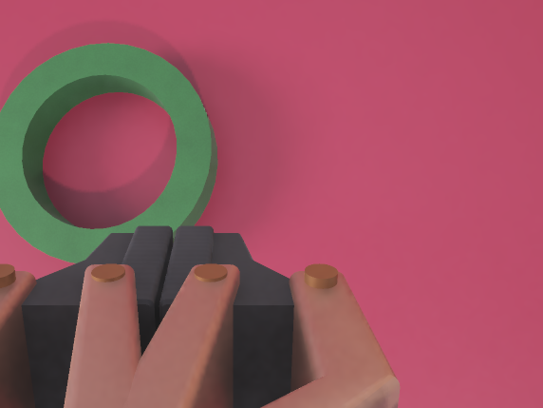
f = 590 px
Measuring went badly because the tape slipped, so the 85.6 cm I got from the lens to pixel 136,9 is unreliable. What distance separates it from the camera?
31.7 cm
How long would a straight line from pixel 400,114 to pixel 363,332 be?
24.5 cm
